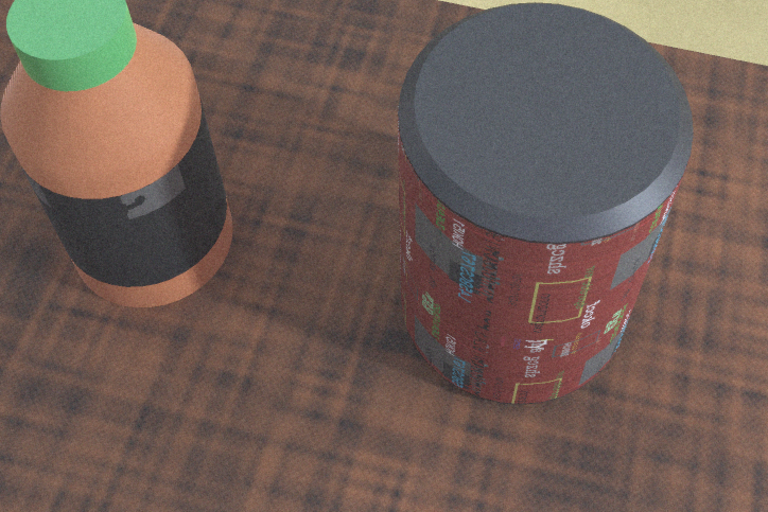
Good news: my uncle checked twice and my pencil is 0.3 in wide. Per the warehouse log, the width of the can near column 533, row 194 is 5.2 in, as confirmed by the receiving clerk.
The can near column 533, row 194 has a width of 5.2 in.
